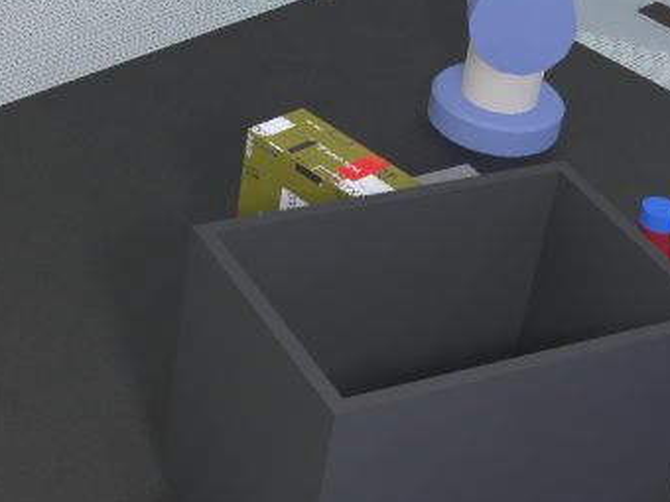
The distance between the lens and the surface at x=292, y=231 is 4 feet.
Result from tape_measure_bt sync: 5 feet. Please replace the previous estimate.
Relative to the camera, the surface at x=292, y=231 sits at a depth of 5 feet.
